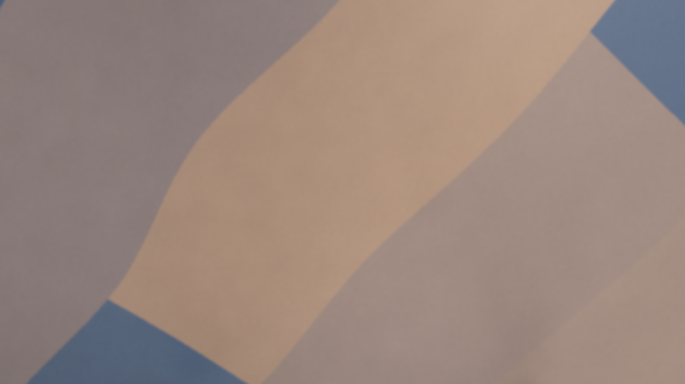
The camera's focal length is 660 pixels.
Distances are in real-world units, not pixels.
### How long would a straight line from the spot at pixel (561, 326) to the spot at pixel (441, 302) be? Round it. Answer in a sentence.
I'd say 1 inch.

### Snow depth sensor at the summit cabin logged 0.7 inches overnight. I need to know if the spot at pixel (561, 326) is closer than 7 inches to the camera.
yes

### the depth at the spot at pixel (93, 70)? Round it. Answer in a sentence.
I'd say 4 inches.

